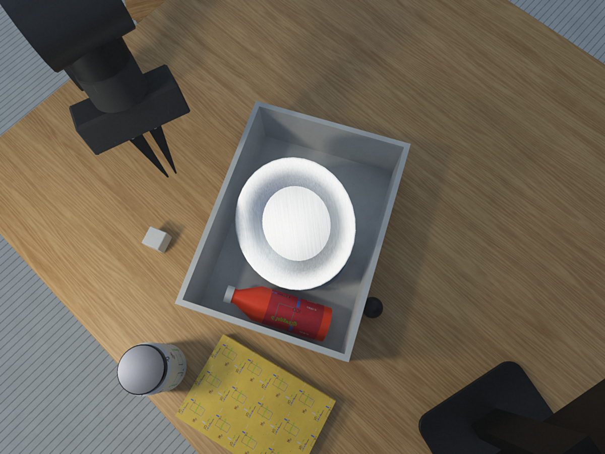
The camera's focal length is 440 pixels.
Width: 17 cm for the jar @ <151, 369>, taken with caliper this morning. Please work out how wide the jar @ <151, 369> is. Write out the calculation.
Physical size = 17.0 cm (given)
So the width is 17.0 cm.
